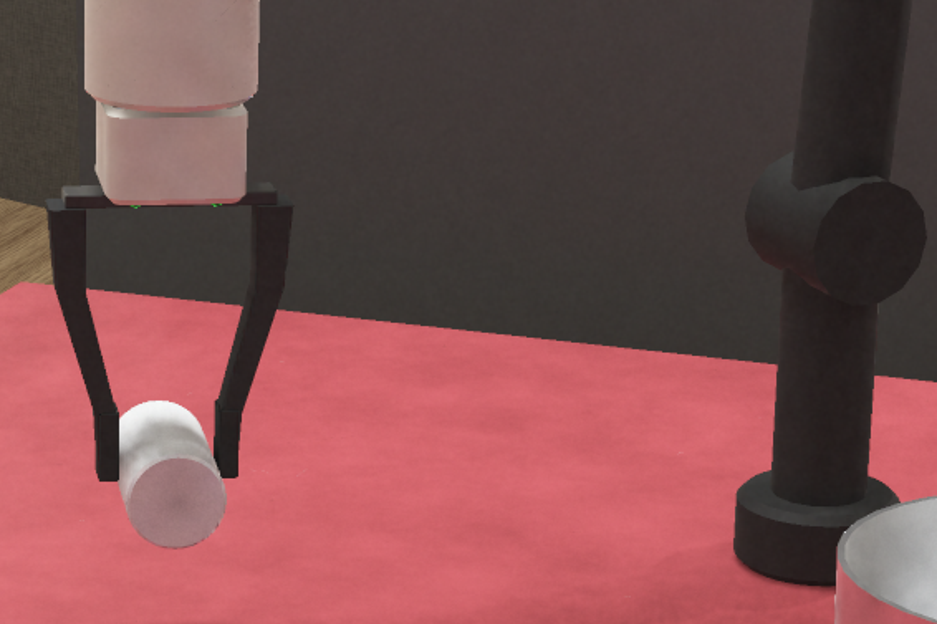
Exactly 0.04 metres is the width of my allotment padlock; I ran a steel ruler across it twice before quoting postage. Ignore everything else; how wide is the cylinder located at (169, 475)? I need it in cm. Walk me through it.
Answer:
Distance from the camera ~ 135.9 cm
Opposite edges: (121, 489), (212, 459)
Apparent size = sqrt((212 - 121)**2 + (489 - 459)**2) = 96 px
Focal length ~ 3230 px
True size = distance from the camera * apparent size / focal length = 135.9 * 96 / 3230 = 4.0 cm
